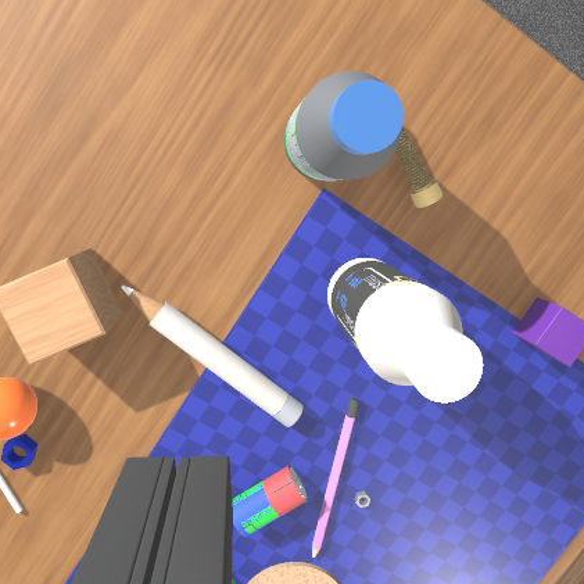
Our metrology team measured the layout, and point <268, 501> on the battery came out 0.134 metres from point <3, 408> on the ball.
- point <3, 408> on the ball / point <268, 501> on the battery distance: 0.134 metres
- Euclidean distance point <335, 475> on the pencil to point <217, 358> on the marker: 0.092 metres
